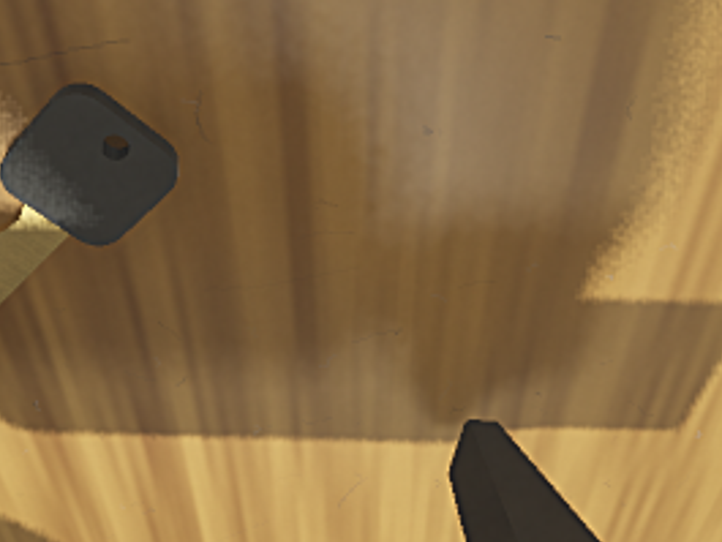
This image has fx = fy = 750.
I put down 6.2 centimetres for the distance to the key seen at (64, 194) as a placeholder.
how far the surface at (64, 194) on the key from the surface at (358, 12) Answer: 4.7 centimetres
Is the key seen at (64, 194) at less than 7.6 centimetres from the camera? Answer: no
